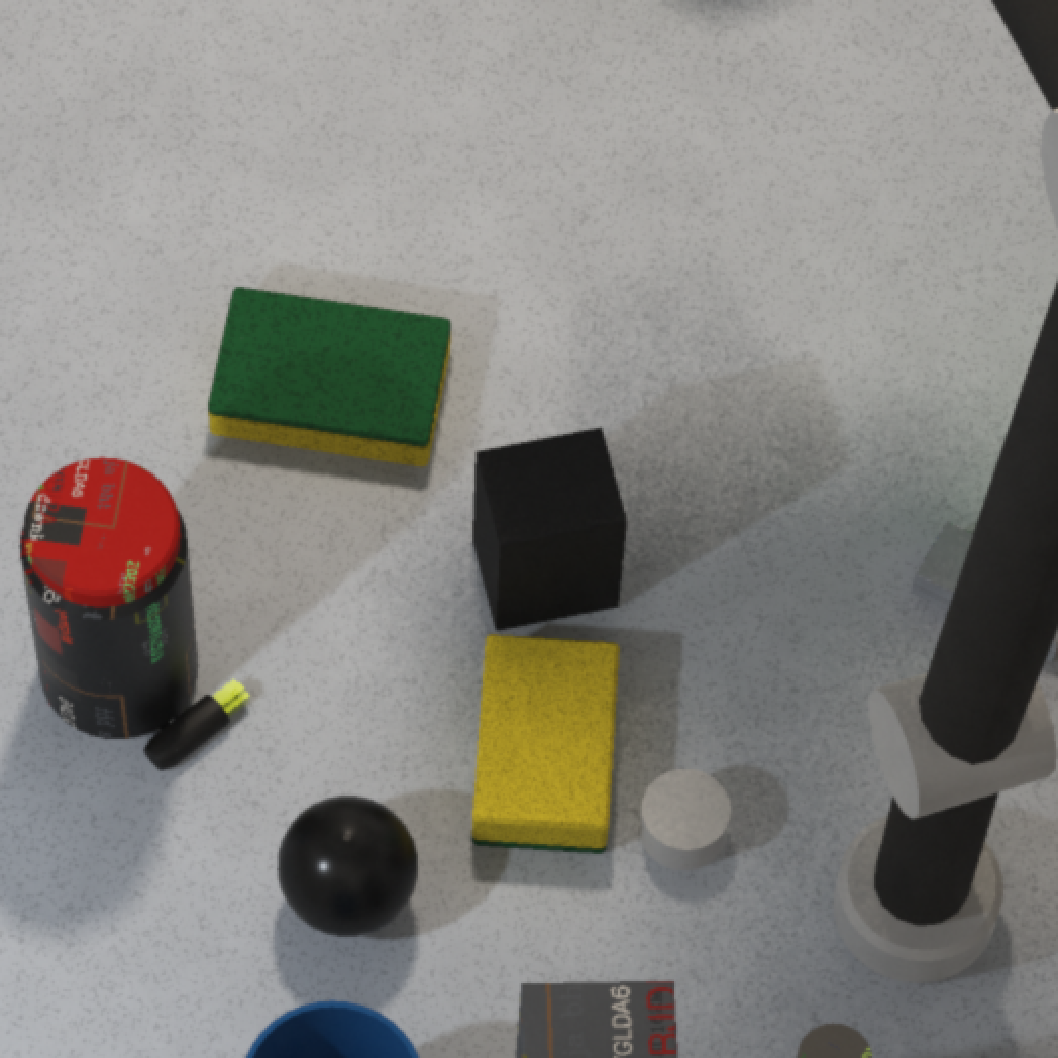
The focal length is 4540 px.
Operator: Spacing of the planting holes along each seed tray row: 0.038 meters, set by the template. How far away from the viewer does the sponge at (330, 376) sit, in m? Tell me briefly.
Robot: Depth: 2.24 meters.
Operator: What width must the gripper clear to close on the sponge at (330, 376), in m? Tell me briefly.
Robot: 0.08 meters or so.
